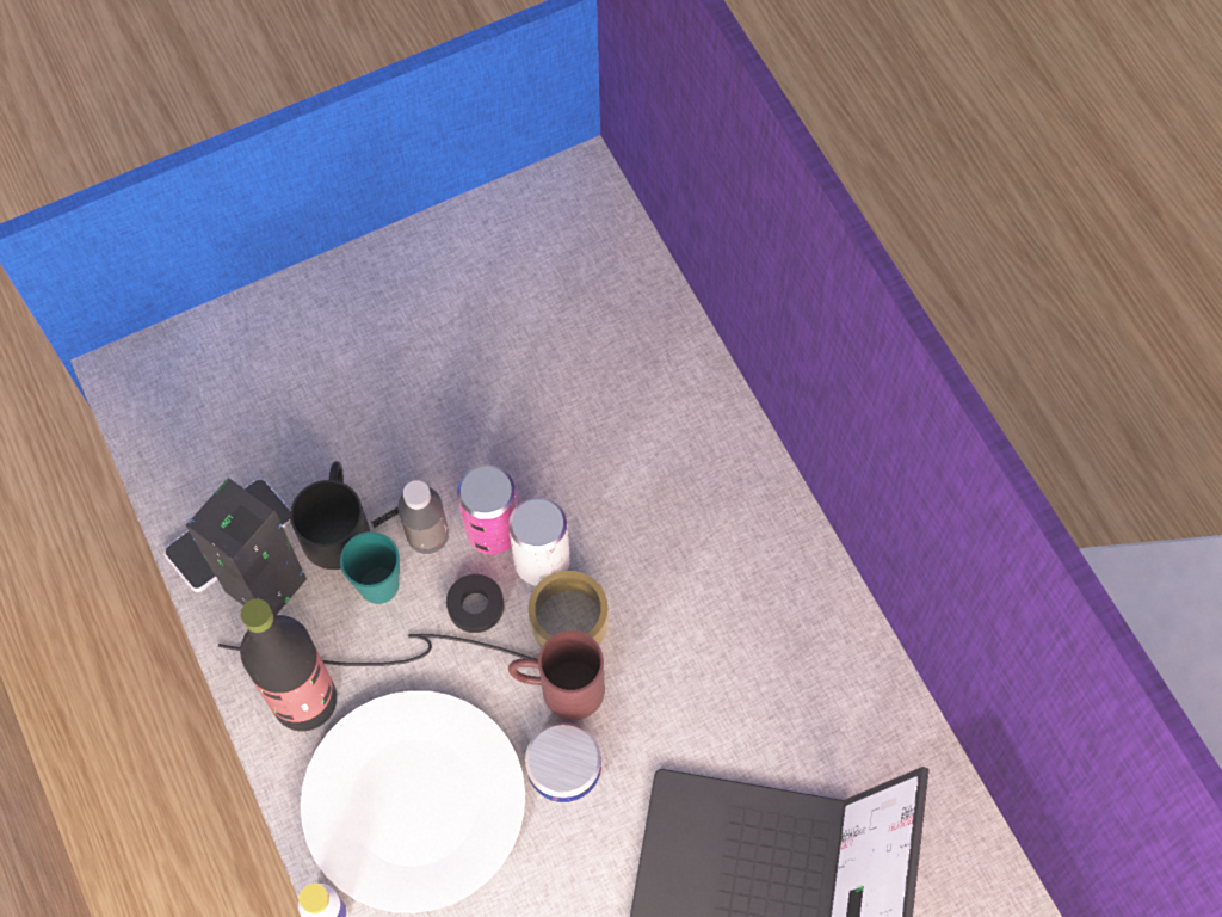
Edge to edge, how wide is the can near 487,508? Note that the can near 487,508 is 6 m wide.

6 m can't be right. It looks like about 6 cm.

